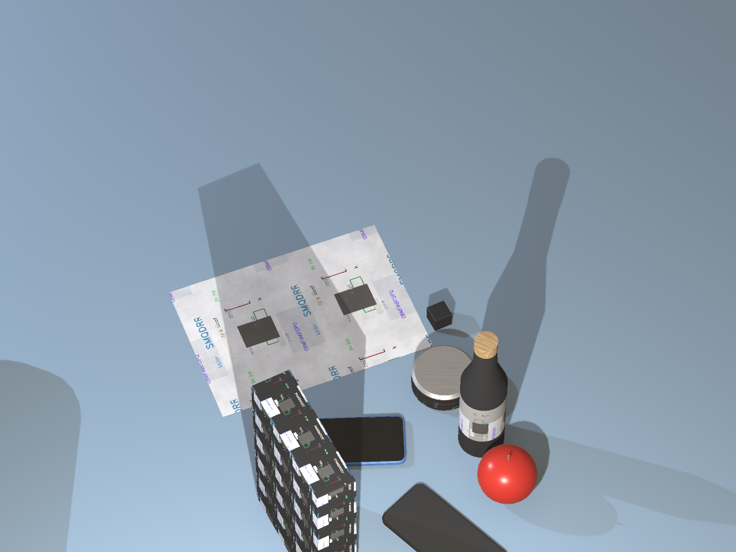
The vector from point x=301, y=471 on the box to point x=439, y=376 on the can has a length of 0.41 metres.
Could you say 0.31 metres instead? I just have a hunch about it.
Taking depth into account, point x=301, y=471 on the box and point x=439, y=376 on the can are 0.41 metres apart.
